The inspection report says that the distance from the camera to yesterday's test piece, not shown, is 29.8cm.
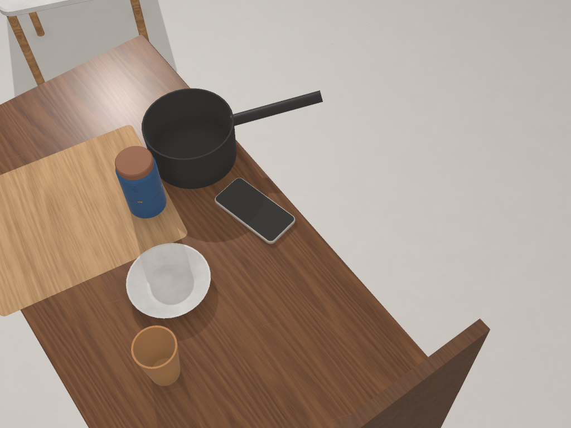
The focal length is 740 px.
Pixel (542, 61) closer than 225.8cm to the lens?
Nope.
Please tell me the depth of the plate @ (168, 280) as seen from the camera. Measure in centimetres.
129.2cm.
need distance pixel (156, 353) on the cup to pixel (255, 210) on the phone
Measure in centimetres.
32.2cm.
